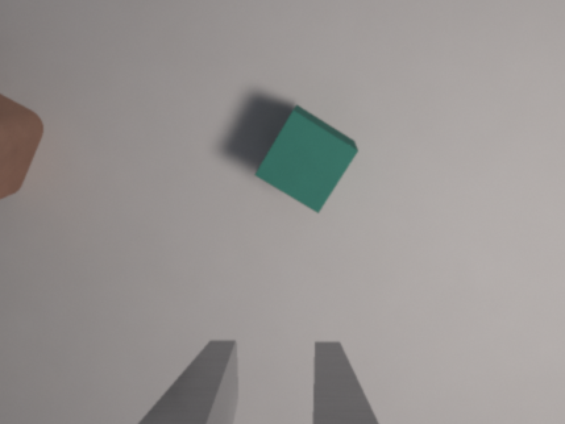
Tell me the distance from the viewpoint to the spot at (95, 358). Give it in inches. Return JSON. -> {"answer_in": 20.3}
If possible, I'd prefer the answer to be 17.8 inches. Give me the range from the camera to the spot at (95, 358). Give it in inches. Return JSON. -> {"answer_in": 20.3}
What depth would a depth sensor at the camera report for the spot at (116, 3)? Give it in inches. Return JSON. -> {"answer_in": 17.1}
